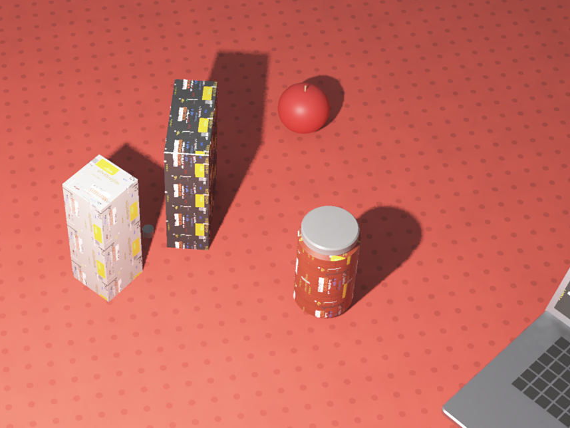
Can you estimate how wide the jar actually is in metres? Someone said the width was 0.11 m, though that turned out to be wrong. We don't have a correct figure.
0.08
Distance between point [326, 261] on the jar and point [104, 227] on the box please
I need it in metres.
0.3
